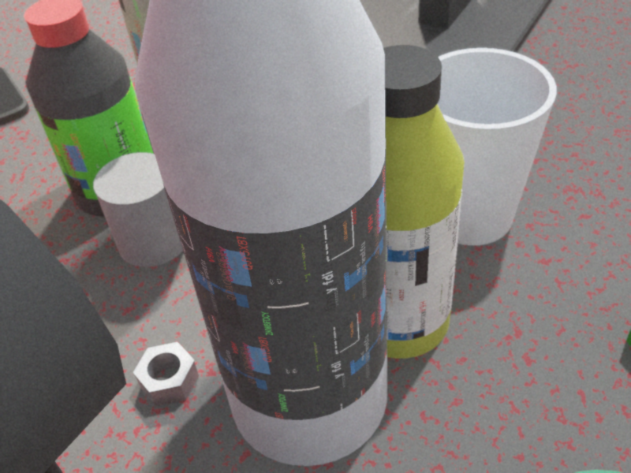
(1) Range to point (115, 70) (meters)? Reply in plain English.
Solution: The distance from the camera to point (115, 70) is 0.403 meters.
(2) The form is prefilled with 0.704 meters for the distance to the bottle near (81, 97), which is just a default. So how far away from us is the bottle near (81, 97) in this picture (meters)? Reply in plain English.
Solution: Relative to the camera, the bottle near (81, 97) sits at a depth of 0.392 meters.
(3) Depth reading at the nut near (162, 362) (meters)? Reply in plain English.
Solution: The distance between the lens and the nut near (162, 362) is 0.366 meters.
